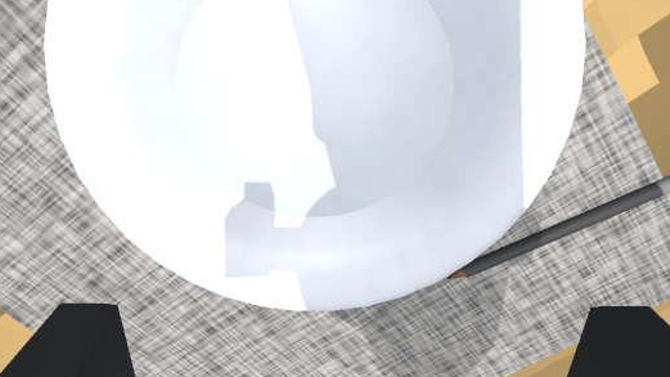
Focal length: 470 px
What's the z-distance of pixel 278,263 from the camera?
9.1 inches
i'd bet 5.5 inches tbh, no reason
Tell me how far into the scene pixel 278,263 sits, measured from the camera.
9.1 inches
